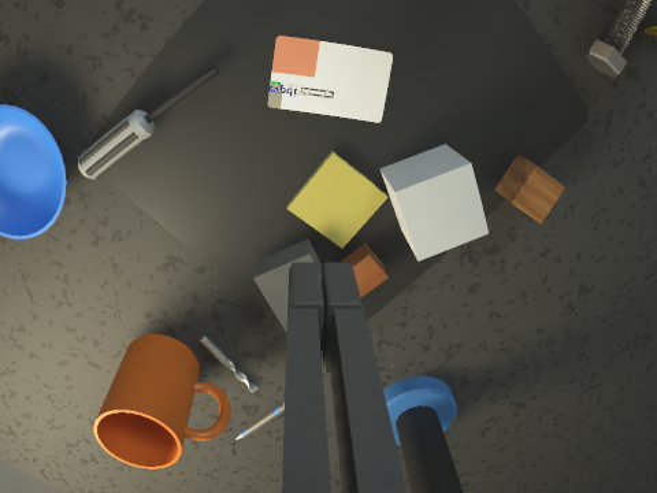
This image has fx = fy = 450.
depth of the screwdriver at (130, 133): 298mm.
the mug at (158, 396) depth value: 338mm.
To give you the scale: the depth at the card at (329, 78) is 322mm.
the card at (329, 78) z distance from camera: 322mm.
